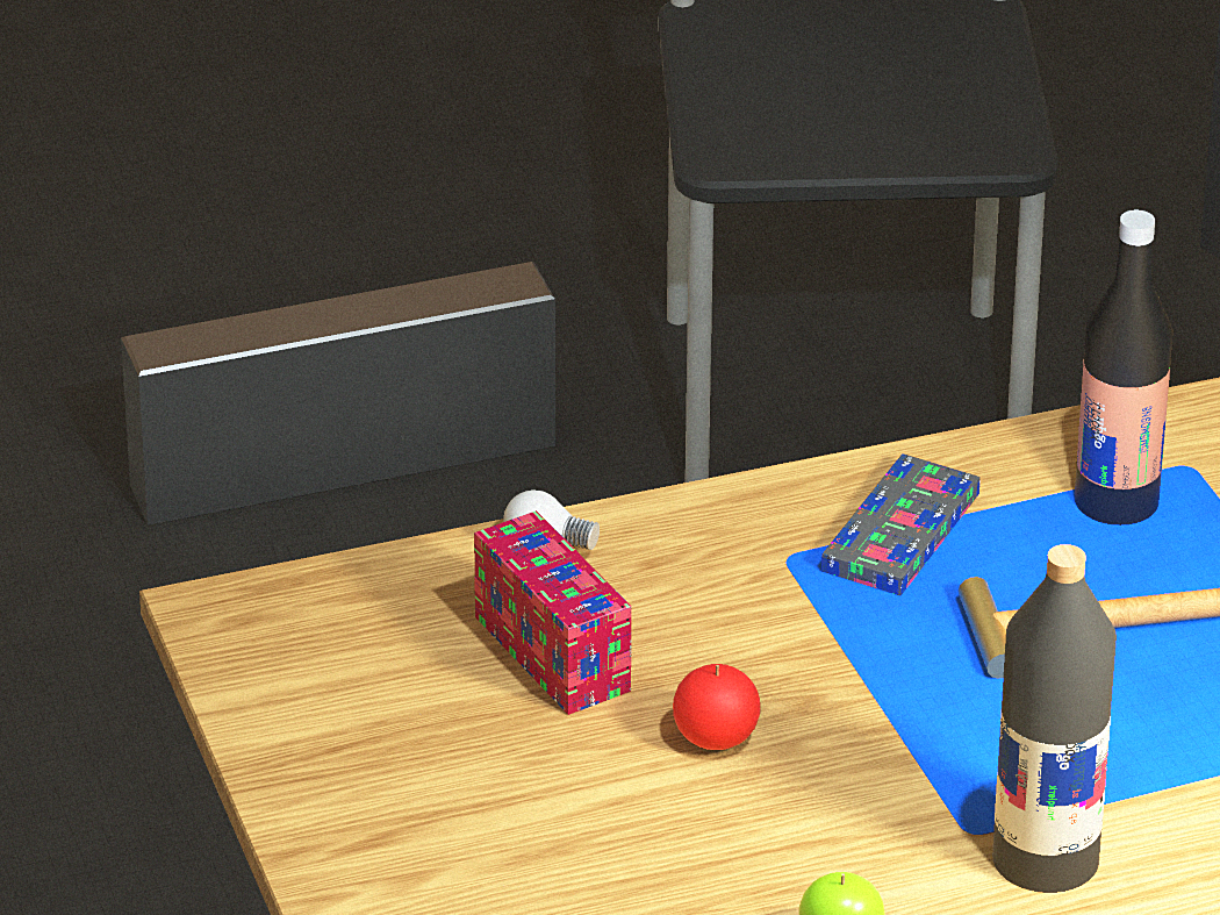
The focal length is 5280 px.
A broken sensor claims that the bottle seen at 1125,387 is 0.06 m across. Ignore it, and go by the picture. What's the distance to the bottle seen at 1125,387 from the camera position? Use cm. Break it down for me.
Physical span ≈ 7.5 cm
Edges: (1083, 364), (1169, 370)
Span in pixels = √((1169 - 1083)² + (370 - 364)²) = 86 px
Depth = focal length × physical span / span in pixels = 5280 × 7.5 / 86 = 460.5 cm
